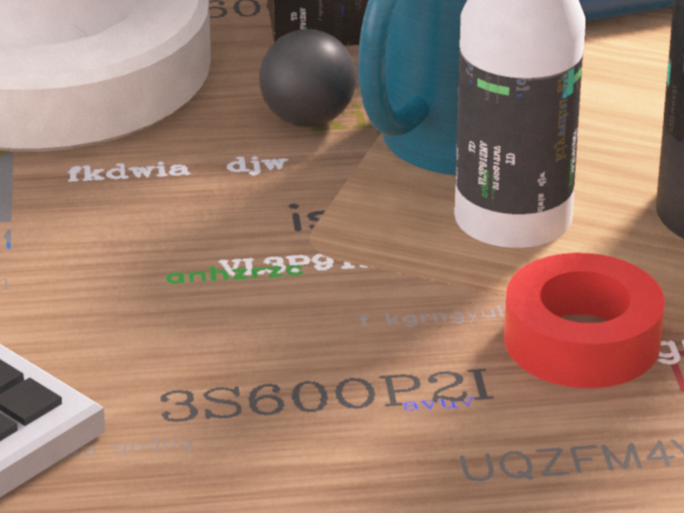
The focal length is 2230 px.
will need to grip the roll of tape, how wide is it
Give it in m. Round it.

0.05

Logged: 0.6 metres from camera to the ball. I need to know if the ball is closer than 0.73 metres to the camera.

Yes

